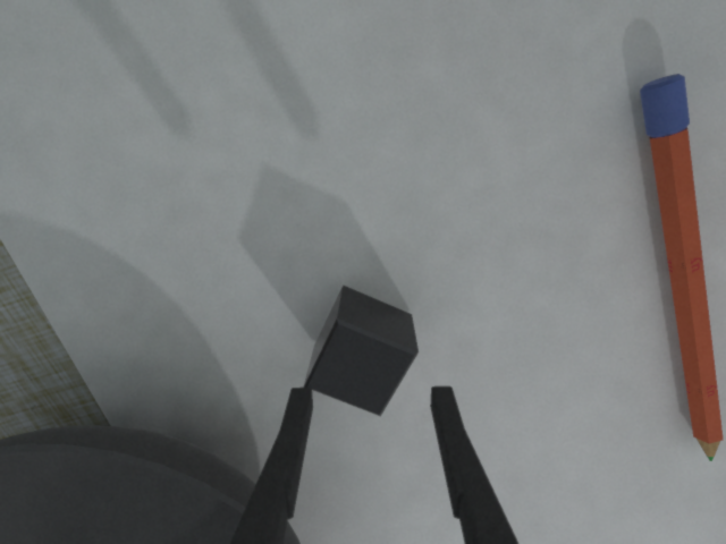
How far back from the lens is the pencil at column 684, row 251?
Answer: The distance from the camera to the pencil at column 684, row 251 is 5 inches.
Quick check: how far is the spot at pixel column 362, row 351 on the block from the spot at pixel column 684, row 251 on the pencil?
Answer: Measured in 3D, the distance from the spot at pixel column 362, row 351 on the block to the spot at pixel column 684, row 251 on the pencil is 4.1 inches.
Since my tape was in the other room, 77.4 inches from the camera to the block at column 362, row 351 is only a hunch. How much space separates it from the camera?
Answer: In camera coordinates, the block at column 362, row 351 has a depth of 4.9 inches.
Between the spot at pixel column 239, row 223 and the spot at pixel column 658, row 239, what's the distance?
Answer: The segment joining the spot at pixel column 239, row 223 and the spot at pixel column 658, row 239 has a length of 5.5 inches.
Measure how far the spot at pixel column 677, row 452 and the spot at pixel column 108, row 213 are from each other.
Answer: Taking depth into account, the spot at pixel column 677, row 452 and the spot at pixel column 108, row 213 are 9.4 inches apart.
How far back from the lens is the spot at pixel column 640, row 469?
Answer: The camera sees the spot at pixel column 640, row 469 at a depth of 6.8 inches.
